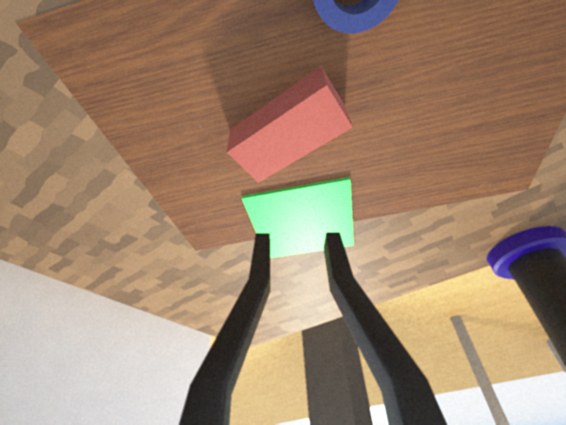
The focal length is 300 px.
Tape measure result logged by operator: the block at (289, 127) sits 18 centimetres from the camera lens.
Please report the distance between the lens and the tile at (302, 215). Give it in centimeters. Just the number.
27.2
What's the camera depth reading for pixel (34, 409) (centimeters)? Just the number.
36.1
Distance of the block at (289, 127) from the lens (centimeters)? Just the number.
18
